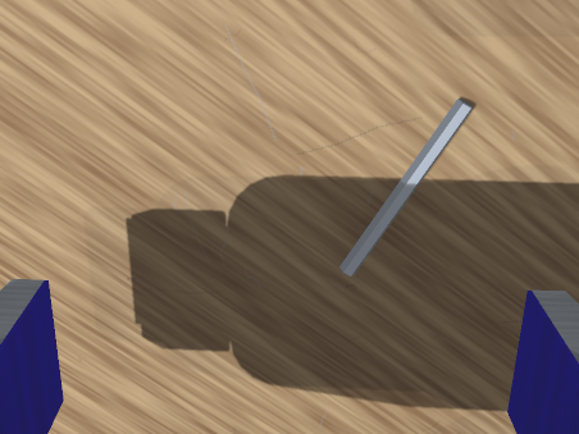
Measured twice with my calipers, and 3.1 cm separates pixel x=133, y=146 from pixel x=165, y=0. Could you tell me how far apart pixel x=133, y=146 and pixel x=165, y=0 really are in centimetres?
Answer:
3.1 cm
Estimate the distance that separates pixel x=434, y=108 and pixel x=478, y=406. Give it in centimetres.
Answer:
7.5 cm
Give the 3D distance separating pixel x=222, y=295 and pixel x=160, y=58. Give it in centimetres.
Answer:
5.5 cm
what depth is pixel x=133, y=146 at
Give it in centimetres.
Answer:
14.2 cm
